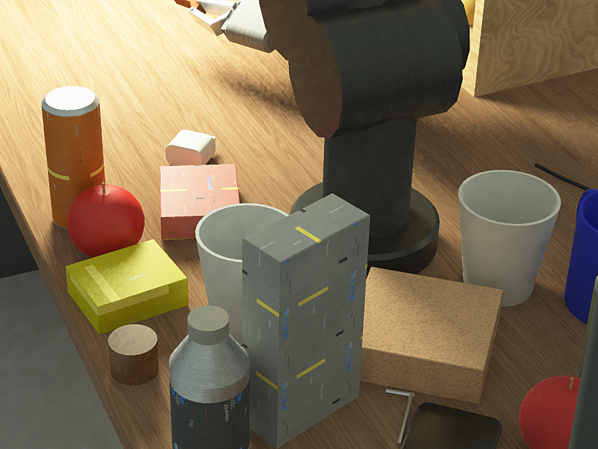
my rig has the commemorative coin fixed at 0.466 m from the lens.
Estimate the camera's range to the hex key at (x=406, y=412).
1.085 m
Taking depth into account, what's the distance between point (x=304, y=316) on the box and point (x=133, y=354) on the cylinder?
0.171 m
